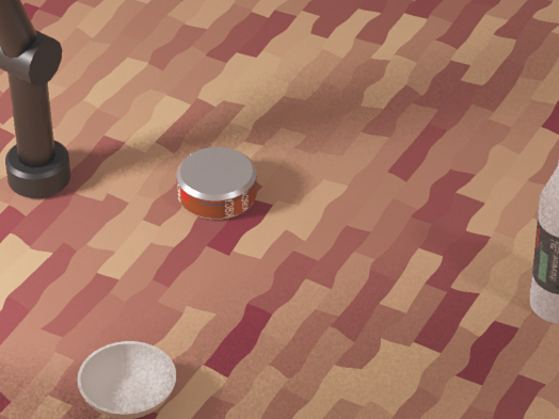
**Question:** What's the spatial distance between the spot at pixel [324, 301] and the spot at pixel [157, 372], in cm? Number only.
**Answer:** 20

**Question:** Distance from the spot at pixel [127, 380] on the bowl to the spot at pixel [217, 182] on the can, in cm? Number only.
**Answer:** 27

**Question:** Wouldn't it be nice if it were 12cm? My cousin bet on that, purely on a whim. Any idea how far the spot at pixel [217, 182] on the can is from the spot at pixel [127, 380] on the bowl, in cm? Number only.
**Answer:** 27

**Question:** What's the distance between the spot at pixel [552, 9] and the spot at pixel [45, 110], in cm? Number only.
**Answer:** 65

